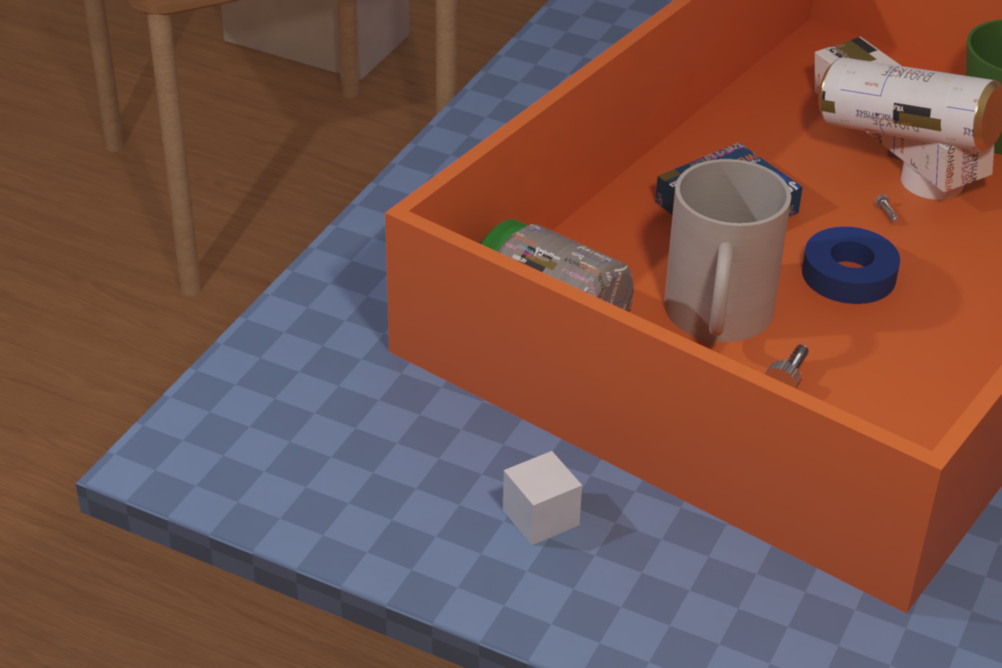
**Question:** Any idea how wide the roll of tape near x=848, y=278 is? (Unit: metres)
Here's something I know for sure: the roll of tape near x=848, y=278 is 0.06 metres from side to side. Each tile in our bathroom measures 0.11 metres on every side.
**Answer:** 0.06

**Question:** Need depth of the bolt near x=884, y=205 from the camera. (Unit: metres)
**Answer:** 1.23

